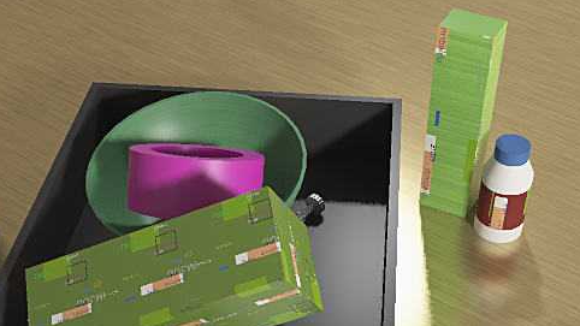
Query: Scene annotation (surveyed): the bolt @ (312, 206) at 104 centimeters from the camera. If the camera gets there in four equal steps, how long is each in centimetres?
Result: That comes to 26 centimeters.
